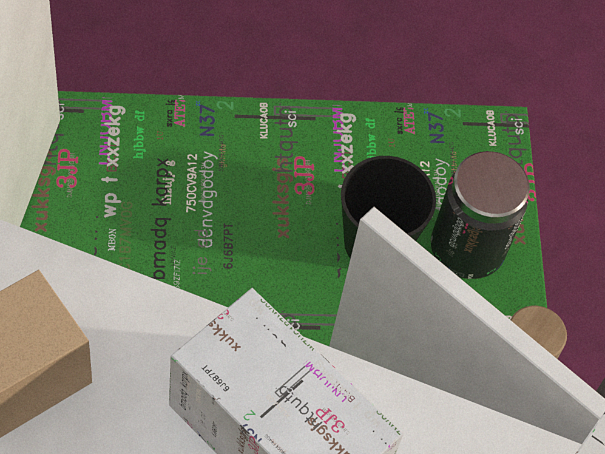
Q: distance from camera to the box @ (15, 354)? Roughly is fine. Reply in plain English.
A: Roughly 36 in from the viewpoint.
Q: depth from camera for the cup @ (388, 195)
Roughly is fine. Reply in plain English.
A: That's 54 in.
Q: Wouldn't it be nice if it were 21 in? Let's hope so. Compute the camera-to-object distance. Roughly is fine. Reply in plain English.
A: 54 in from the camera.
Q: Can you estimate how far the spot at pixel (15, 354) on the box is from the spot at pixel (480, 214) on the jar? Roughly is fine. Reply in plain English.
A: Close to 20 in.
